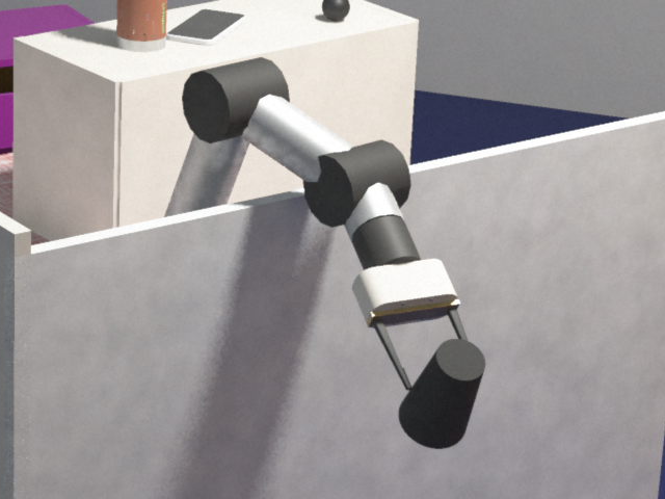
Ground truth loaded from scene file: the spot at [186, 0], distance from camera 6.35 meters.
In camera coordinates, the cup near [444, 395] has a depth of 2.53 meters.
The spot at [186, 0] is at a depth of 6.35 meters.
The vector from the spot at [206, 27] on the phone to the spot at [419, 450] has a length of 0.65 meters.
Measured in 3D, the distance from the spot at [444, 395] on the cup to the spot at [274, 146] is 0.34 meters.
